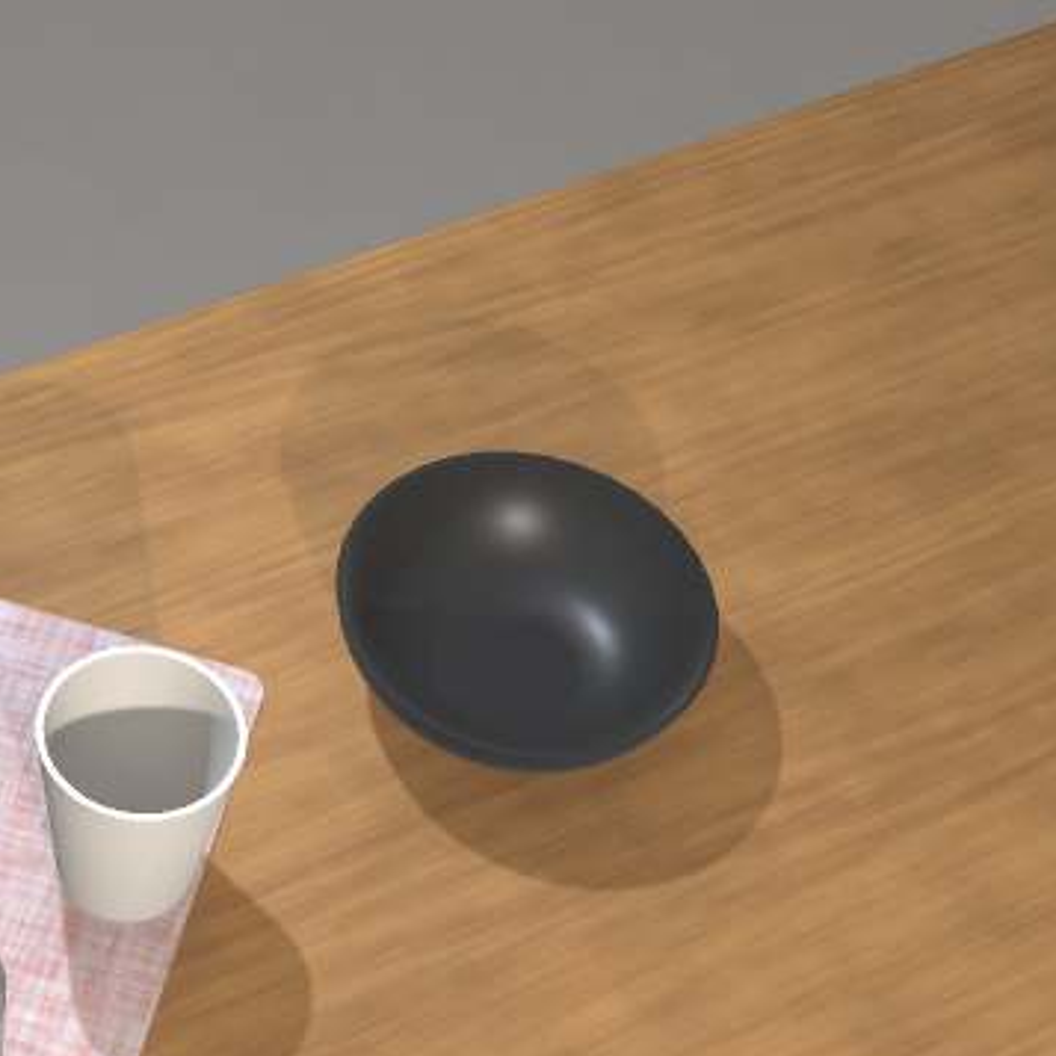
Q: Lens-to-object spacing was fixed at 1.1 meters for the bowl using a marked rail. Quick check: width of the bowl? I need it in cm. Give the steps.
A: Depth = 110.0 cm (given)
Edge pixels: (341, 613), (717, 613)
Size in pixels = 717 - 341 = 376 px
Focal length: about 2500 px
Real size = depth * size in pixels / focal length = 110.0 * 376 / 2500 = 16.5 cm
